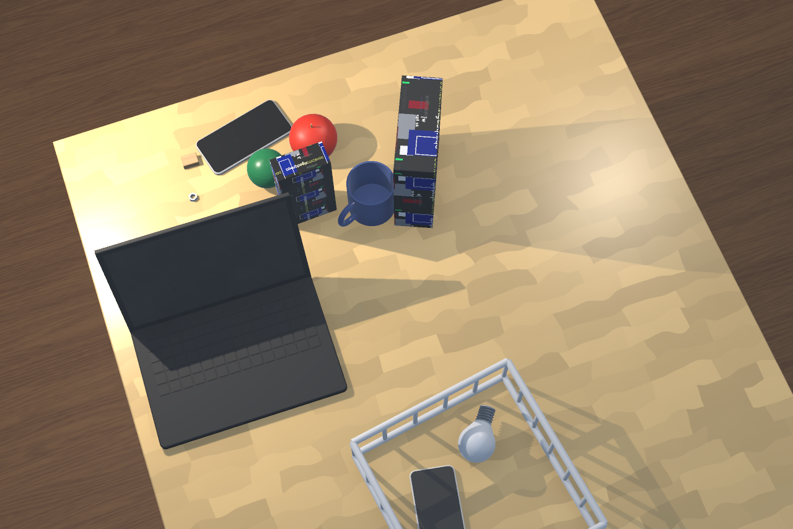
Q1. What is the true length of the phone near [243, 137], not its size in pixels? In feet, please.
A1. Approx. 0.5 ft.

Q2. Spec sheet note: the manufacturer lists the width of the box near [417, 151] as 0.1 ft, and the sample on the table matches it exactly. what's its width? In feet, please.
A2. 0.1 ft.

